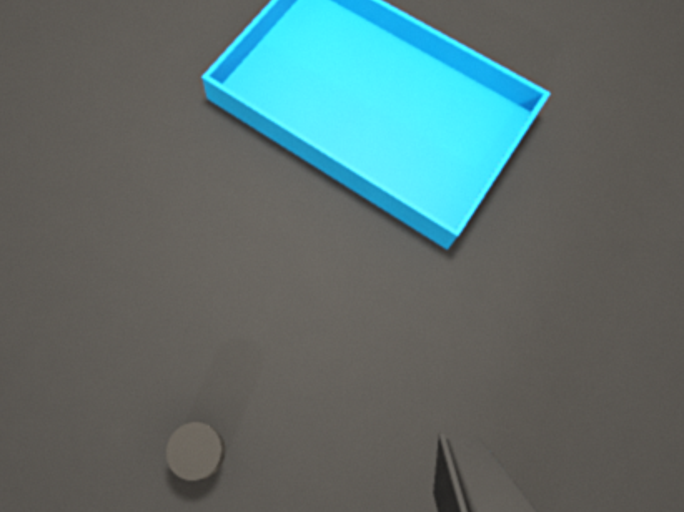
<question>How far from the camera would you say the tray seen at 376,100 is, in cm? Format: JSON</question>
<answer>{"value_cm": 48.5}</answer>
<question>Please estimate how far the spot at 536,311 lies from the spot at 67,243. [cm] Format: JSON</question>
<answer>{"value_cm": 34.6}</answer>
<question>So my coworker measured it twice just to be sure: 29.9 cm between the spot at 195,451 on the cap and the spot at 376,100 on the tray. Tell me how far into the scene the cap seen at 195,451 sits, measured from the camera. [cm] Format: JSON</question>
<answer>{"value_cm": 36.7}</answer>
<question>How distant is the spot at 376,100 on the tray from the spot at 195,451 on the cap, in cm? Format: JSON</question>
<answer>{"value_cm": 29.9}</answer>
